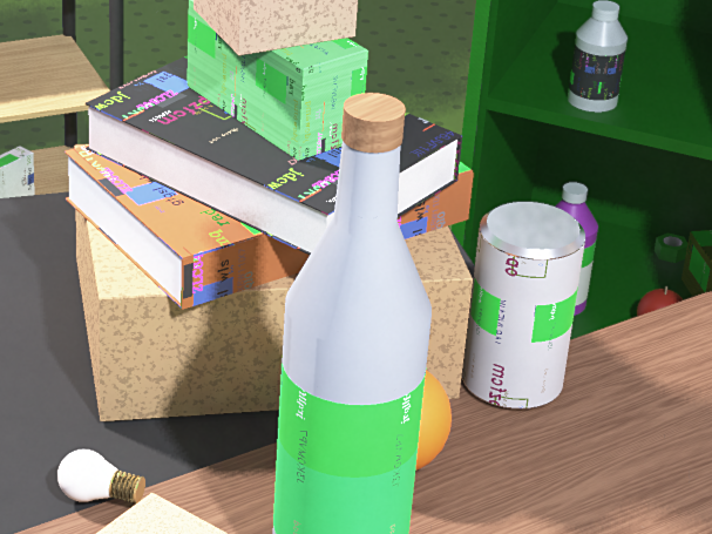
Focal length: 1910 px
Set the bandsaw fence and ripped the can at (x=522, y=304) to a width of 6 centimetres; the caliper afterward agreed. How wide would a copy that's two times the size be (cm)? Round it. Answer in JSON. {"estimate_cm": 12}
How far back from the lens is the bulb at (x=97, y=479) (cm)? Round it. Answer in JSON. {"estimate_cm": 105}
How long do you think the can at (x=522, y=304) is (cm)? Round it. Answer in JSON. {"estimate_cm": 13}
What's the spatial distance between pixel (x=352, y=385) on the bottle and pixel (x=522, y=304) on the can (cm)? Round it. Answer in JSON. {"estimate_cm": 23}
